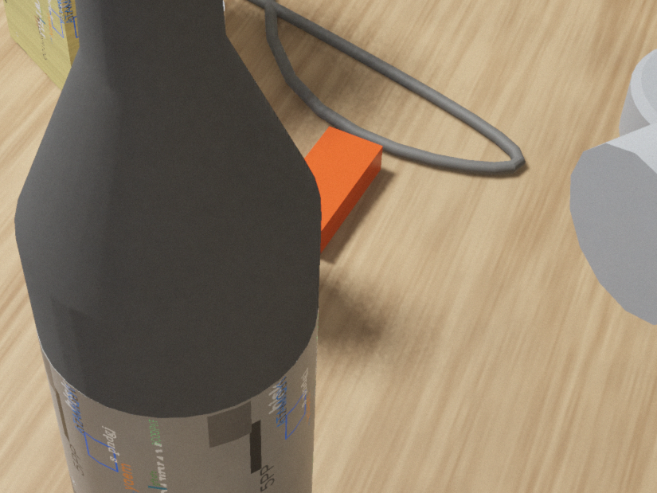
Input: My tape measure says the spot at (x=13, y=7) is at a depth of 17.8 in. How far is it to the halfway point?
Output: 8.9 in
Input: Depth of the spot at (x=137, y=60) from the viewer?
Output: 7.3 in
